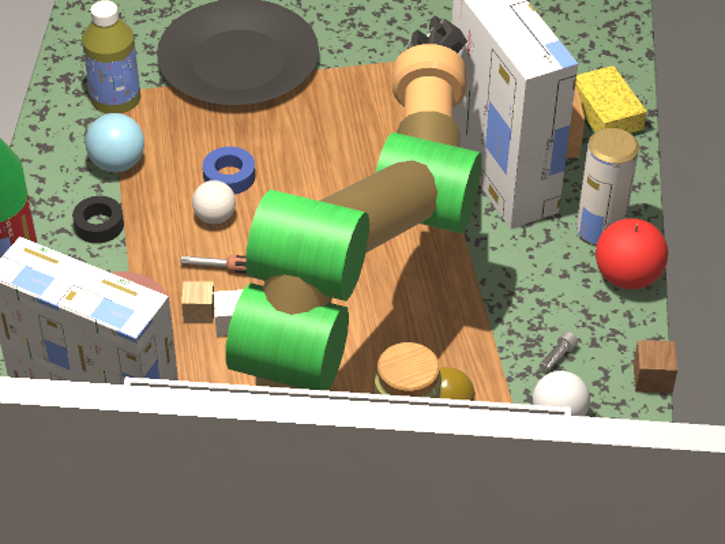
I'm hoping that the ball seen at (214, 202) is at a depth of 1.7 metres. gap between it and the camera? 1.88 metres
